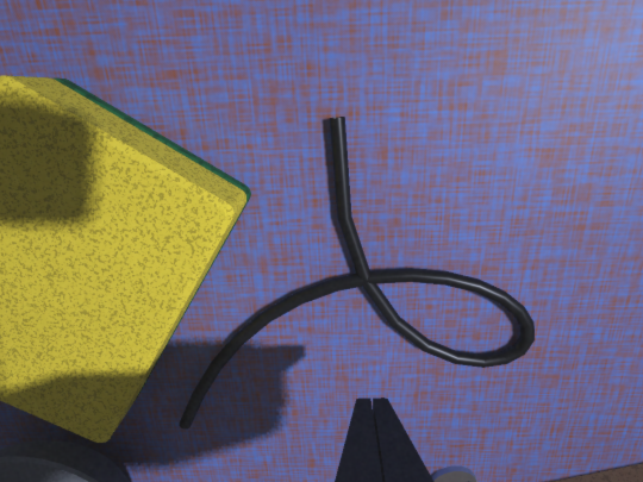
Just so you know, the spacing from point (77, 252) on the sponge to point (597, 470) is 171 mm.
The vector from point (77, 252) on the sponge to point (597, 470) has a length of 171 mm.
